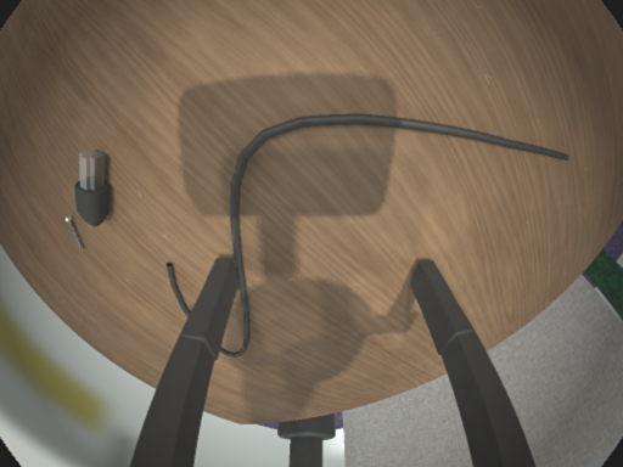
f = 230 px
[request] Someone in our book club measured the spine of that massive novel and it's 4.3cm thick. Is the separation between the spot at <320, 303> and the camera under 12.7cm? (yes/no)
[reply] Yes
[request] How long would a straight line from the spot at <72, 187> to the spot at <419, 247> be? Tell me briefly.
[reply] Just about 18.1cm.
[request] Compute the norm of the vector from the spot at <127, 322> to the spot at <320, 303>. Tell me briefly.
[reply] 16cm
